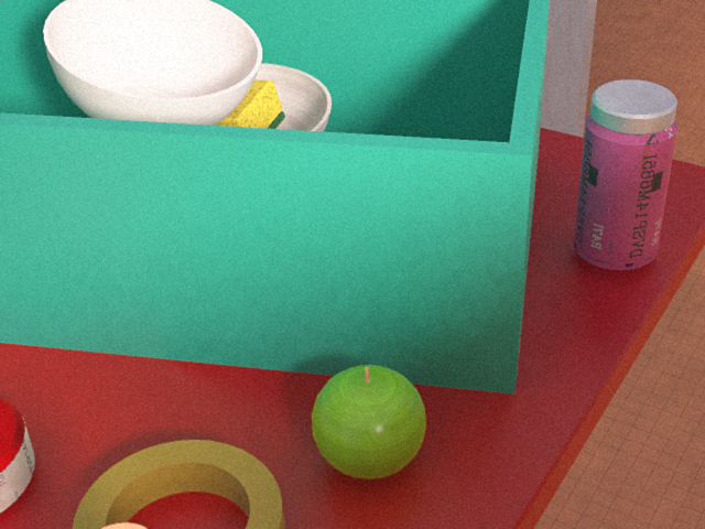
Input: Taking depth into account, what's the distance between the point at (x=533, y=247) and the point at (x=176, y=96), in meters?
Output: 0.284 meters
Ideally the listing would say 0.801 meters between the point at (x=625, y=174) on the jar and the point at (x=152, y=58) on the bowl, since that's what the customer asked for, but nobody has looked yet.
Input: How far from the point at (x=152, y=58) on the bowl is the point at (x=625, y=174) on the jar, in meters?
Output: 0.347 meters
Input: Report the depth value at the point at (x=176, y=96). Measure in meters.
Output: 0.755 meters
